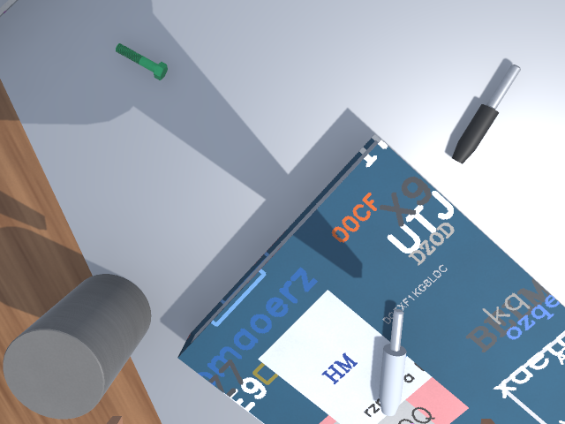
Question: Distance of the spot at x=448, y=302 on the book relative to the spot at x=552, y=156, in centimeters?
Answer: 7.4 centimeters

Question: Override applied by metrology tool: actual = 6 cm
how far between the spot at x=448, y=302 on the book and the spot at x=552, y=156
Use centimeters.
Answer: 6 centimeters

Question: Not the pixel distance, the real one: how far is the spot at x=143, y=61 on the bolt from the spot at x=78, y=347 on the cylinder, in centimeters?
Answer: 9.2 centimeters

